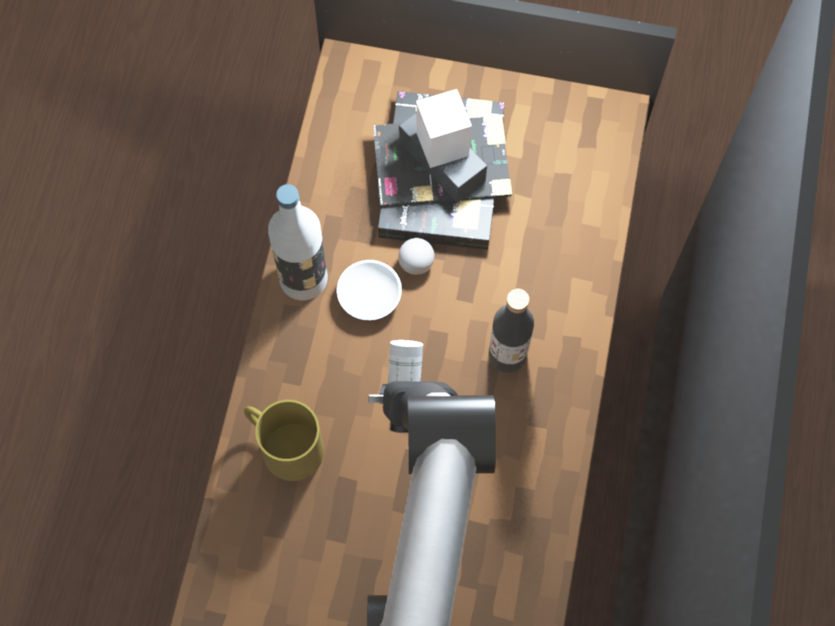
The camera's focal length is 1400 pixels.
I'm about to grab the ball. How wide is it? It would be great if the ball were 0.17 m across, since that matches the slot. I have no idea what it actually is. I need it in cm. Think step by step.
Distance from the camera ≈ 217.1 cm
Opposite edges: (399, 256), (434, 256)
Size in pixels = 434 − 399 = 35 px
True size = distance from the camera × size in pixels ÷ focal length = 217.1 × 35 ÷ 1400 = 5.4 cm
